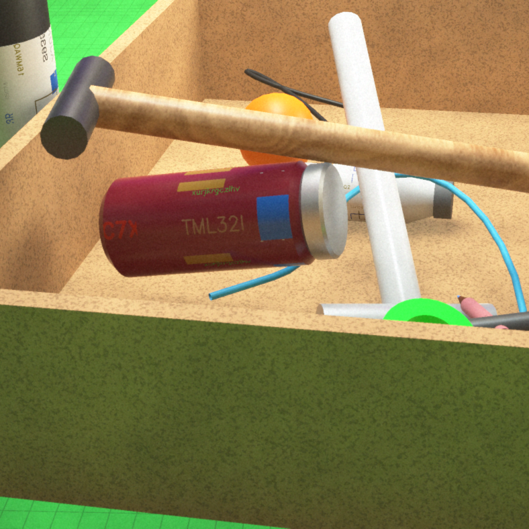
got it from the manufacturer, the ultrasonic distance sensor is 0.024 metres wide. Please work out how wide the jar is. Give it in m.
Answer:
About 0.064 metres.
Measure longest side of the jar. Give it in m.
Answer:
About 0.156 metres.
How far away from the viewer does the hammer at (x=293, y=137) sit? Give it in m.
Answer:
About 0.707 metres.
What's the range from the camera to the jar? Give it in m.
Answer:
About 0.71 metres.
